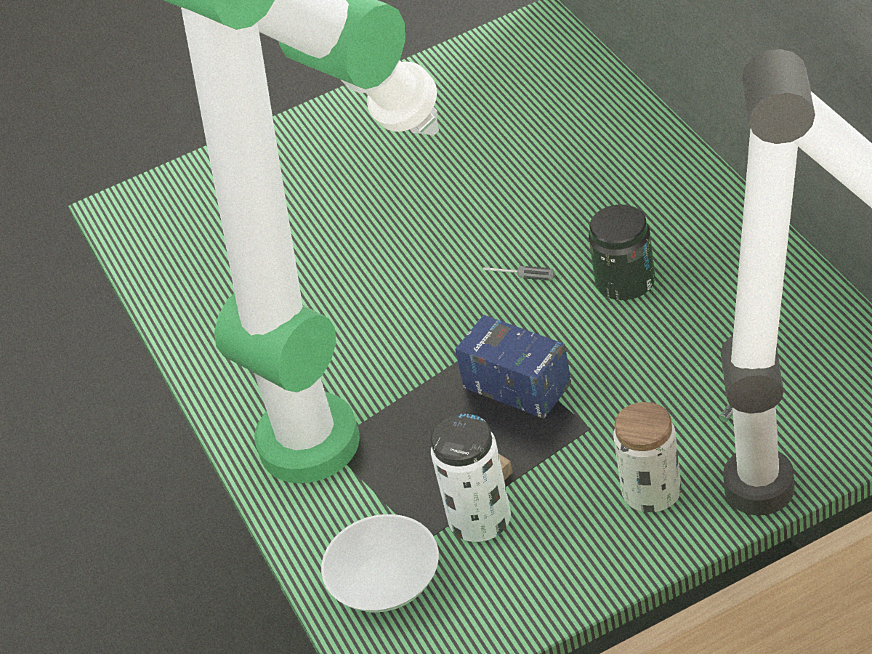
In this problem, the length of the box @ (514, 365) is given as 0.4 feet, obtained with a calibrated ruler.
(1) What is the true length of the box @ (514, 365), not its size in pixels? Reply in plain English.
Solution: The true length of the box @ (514, 365), not its pixel size, is 0.4 feet.
